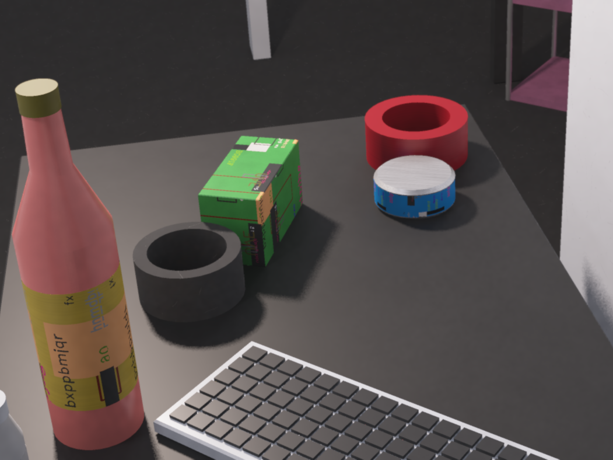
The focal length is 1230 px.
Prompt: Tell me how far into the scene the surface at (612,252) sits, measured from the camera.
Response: 144.3 cm

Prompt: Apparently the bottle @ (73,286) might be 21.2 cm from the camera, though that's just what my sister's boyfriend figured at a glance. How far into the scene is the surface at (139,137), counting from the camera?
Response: 290.6 cm

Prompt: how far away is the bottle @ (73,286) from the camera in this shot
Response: 91.3 cm

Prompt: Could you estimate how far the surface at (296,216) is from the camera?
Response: 129.6 cm

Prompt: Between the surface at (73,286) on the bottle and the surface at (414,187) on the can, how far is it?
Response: 45.8 cm

